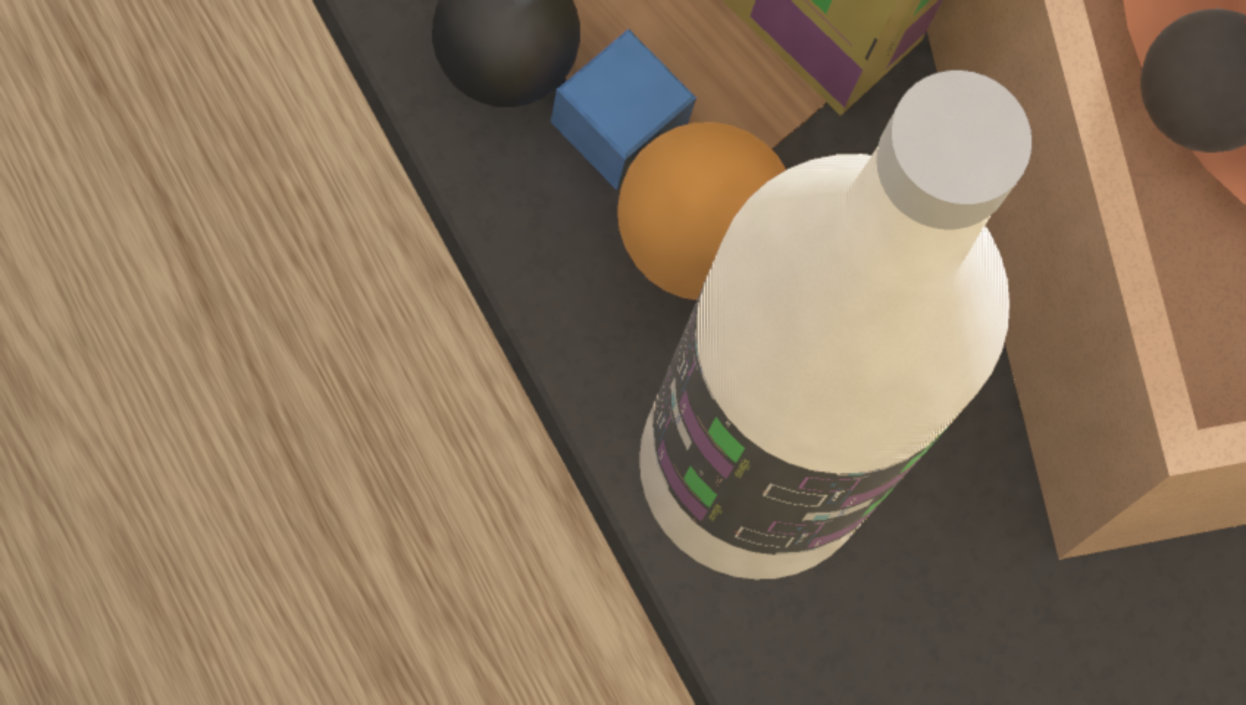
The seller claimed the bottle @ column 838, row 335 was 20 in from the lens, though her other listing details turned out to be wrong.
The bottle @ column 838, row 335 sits 24 in from the camera.
